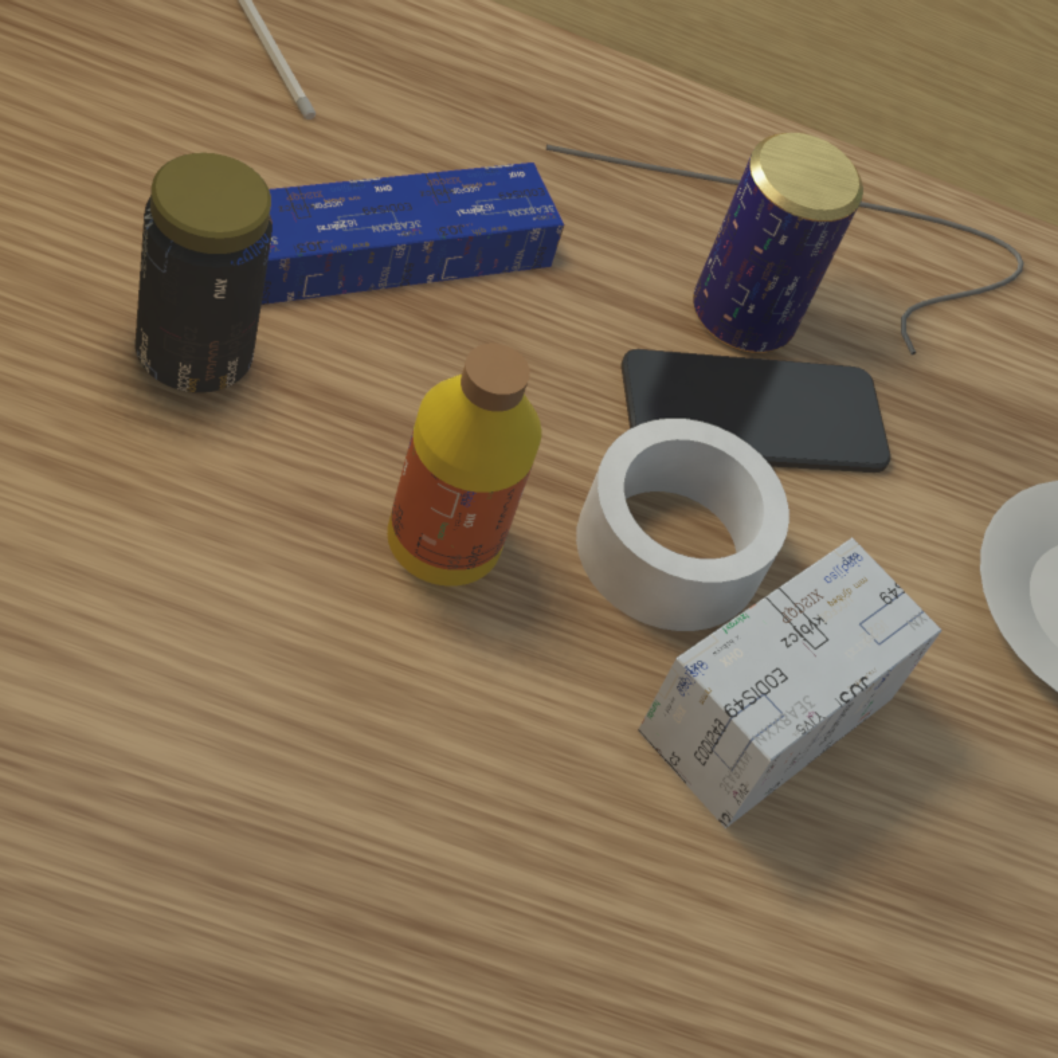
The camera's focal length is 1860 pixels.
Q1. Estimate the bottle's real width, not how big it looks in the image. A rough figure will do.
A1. 0.06 meters

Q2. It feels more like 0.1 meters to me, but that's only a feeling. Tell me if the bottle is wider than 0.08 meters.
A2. No

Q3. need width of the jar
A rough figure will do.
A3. 0.06 meters

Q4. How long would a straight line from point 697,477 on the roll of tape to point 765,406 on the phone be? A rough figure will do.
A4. 0.08 meters

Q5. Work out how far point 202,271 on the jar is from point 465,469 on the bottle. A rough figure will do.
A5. 0.16 meters

